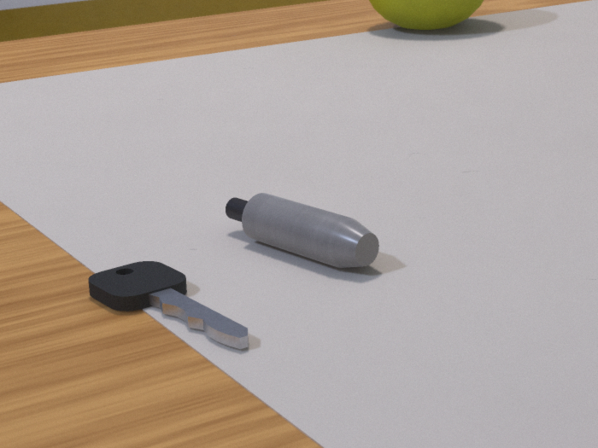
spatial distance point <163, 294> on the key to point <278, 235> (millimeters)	38
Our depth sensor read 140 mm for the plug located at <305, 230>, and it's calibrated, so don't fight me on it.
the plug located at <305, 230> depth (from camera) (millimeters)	140
